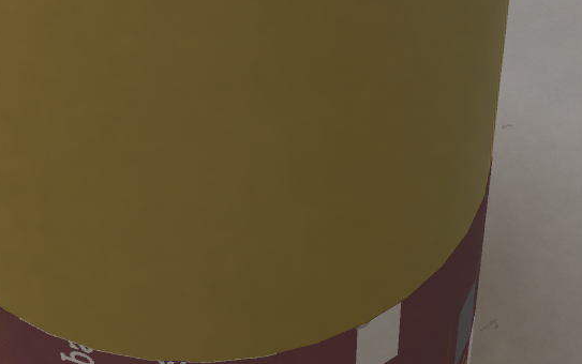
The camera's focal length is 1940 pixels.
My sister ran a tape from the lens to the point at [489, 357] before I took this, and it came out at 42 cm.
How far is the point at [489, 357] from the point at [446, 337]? Straight line: 16.7 cm.
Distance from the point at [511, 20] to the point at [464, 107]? I get 27.4 cm.
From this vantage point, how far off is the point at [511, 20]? 49.3 cm from the camera.
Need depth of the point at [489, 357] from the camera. 42 cm, as you mentioned.
